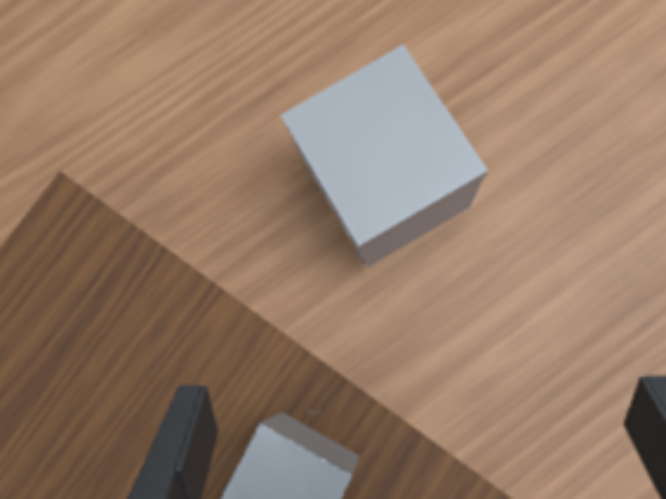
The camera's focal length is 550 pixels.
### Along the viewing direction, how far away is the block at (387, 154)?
about 188 mm

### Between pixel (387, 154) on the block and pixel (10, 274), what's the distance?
about 179 mm

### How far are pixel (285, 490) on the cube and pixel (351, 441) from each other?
about 42 mm

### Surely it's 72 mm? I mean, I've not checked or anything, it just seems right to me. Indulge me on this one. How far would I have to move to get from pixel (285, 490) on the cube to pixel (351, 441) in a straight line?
about 42 mm

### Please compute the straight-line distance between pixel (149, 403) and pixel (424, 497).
about 119 mm

